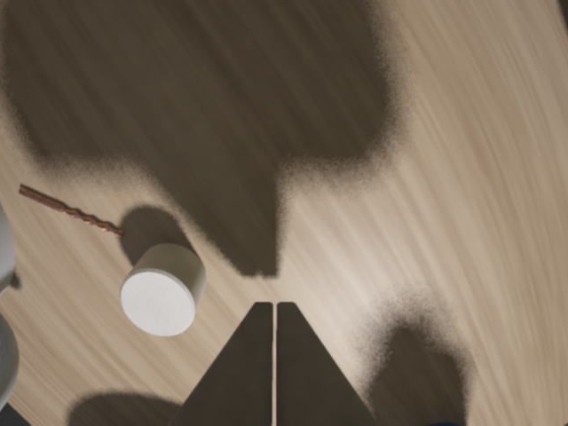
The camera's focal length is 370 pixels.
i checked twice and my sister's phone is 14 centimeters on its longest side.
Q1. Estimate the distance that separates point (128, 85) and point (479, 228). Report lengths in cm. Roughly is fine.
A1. About 15 centimeters.

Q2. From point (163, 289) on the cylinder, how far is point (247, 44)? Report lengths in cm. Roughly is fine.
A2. Roughly 9 centimeters.

